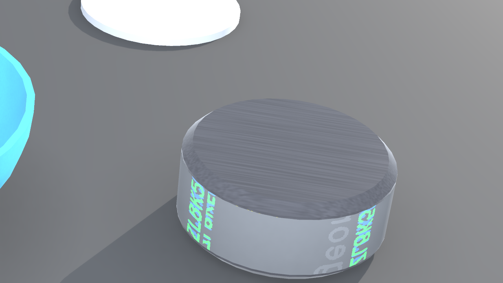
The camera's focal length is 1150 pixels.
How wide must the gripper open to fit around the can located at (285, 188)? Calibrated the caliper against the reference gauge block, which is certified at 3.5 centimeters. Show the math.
Distance from the camera ≈ 44.1 cm
Endpoints: (179, 167), (389, 209)
Size in the image = √((389 − 179)² + (209 − 167)²) = 214 px
Actual size = distance from the camera × size in the image ÷ focal length = 44.1 × 214 ÷ 1150 = 8.2 cm
